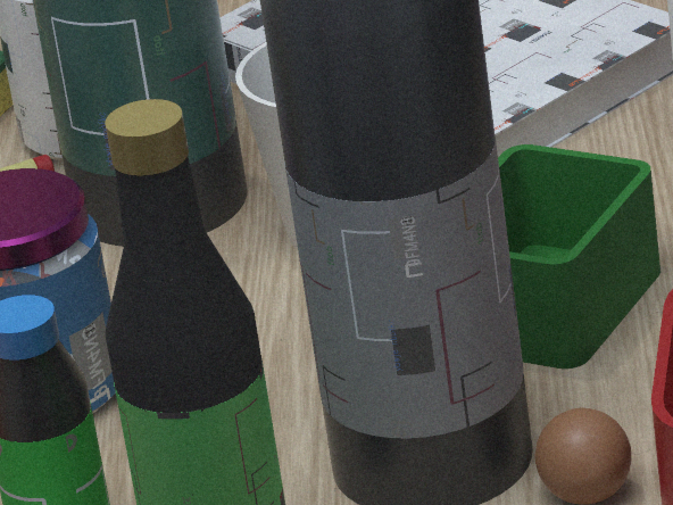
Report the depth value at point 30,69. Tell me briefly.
Depth: 6.1 ft.
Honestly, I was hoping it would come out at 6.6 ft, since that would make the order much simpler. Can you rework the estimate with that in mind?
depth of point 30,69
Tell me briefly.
That's 6.1 ft.
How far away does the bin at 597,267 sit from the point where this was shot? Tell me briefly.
It's about 5.4 ft away.
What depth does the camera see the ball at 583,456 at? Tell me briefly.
Its depth is about 5 ft.
